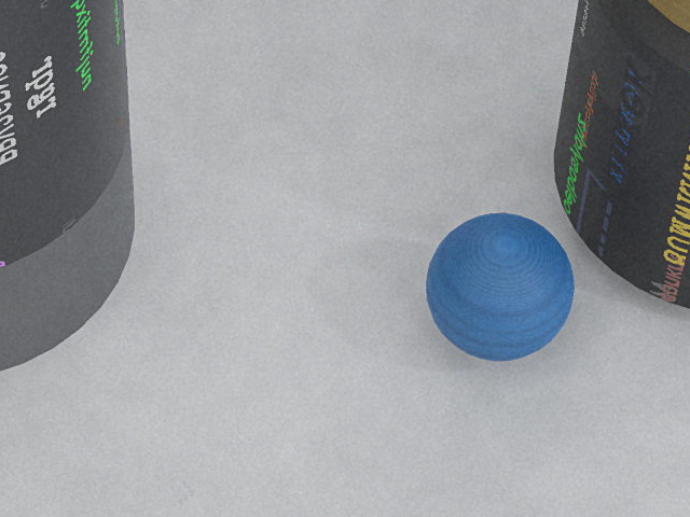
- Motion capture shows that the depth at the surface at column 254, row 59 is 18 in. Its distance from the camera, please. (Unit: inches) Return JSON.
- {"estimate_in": 18}
